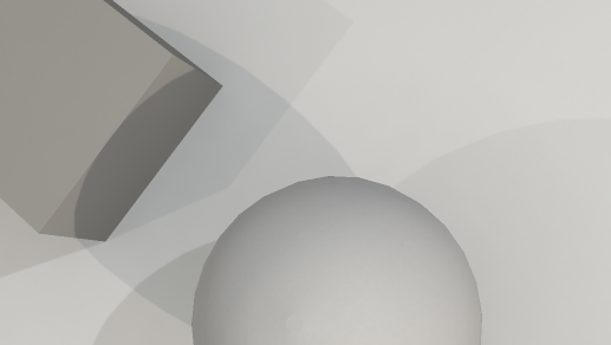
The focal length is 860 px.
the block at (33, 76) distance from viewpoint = 19.8 centimeters.
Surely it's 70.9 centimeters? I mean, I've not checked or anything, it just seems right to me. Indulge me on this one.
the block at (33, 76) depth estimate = 19.8 centimeters.
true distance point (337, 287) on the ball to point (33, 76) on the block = 9.6 centimeters.
